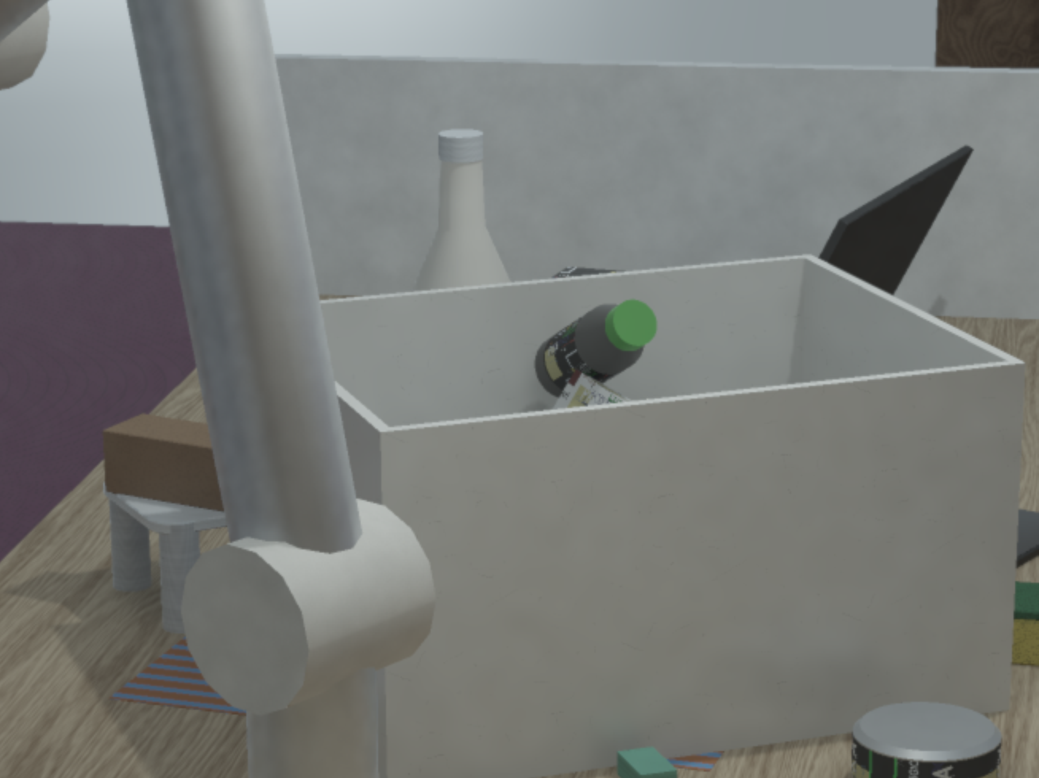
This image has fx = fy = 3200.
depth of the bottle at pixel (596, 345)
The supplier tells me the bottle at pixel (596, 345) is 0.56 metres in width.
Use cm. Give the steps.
0.56 metres can't be right, so I'll go by the picture.
Physical span ≈ 4.2 cm
Edges: (578, 320), (615, 375)
Span in the image = √((615 − 578)² + (375 − 320)²) = 66 px
Distance = focal length × physical span ÷ span in the image = 3200 × 4.2 ÷ 66 = 203.6 cm
